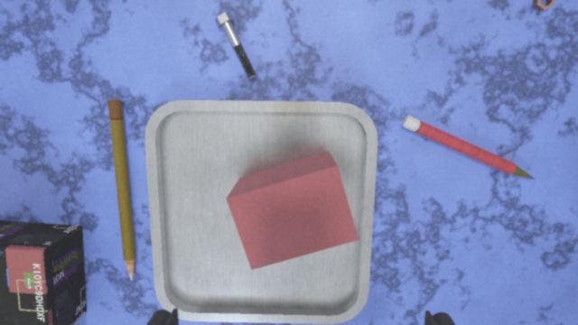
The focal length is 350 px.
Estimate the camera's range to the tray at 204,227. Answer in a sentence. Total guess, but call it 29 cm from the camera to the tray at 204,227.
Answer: Relative to the camera, the tray at 204,227 sits at a depth of 23.5 cm.
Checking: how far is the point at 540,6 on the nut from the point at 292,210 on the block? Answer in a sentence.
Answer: The 3D distance between the point at 540,6 on the nut and the point at 292,210 on the block comes to 18.7 cm.
